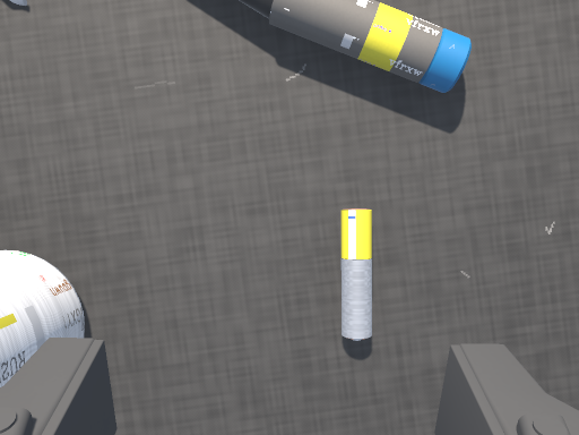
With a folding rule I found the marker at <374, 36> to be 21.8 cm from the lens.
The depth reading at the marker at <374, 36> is 21.8 cm.
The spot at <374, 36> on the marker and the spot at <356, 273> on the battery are 10.4 cm apart.
